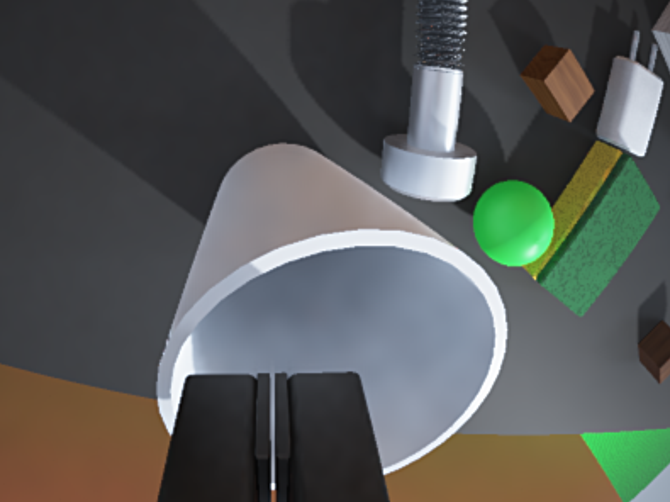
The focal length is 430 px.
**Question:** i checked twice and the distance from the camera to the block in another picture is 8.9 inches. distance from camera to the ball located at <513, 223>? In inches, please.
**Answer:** 6.9 inches

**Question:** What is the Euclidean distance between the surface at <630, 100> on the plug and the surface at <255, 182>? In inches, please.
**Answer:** 7.9 inches

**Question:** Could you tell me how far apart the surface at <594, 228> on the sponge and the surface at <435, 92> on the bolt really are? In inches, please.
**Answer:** 4.8 inches

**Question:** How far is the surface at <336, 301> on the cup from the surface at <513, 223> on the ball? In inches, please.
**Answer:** 3.3 inches

